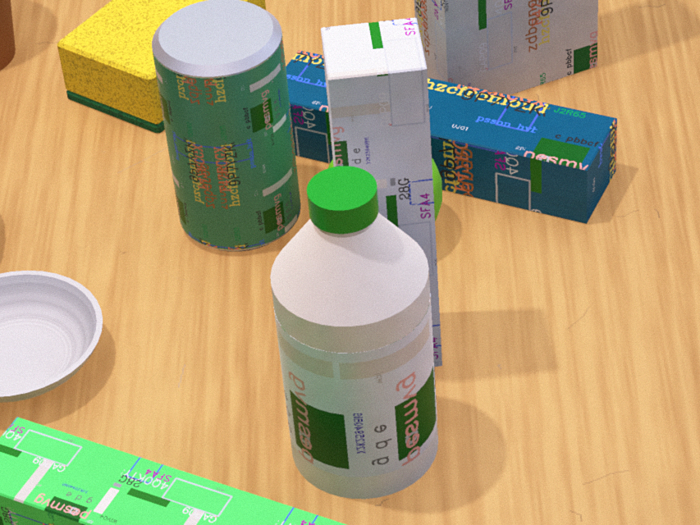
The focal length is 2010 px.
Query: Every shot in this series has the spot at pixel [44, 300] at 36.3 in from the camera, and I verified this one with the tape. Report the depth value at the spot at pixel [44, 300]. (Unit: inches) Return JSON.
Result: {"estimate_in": 36.3}
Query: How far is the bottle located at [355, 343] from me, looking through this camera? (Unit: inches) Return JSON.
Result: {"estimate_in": 30.4}
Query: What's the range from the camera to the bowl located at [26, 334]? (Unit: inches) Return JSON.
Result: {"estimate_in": 36}
